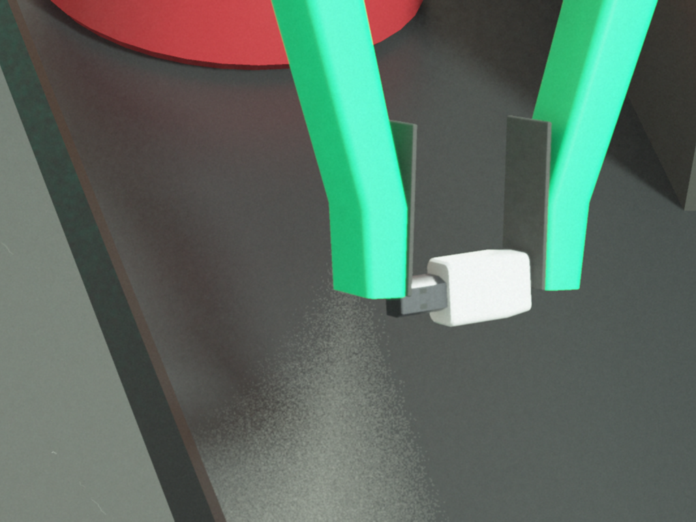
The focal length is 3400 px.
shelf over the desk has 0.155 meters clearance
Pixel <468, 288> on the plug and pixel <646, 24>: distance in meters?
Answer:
0.073 meters
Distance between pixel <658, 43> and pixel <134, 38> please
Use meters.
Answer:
0.155 meters
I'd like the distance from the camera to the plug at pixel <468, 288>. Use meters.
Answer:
0.763 meters
